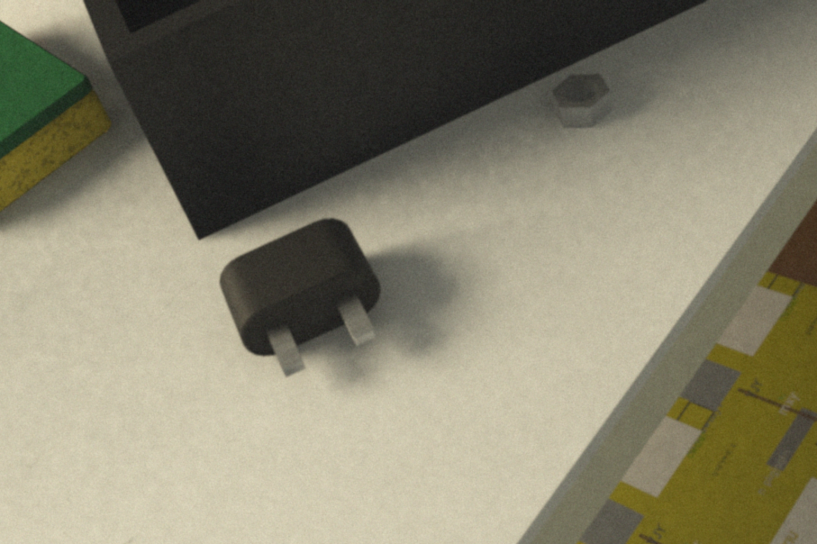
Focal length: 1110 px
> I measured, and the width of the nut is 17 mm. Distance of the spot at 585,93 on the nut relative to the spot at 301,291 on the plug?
120 mm
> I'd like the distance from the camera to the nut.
354 mm
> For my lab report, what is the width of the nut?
17 mm
